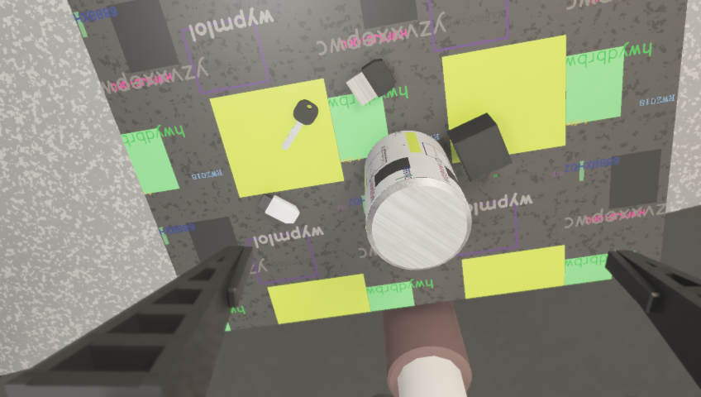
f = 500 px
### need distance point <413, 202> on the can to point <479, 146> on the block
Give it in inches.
3.7 inches

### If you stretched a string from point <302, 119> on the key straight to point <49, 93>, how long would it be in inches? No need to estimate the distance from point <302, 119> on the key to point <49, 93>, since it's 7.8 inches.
7.8 inches

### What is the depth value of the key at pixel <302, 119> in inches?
15.3 inches

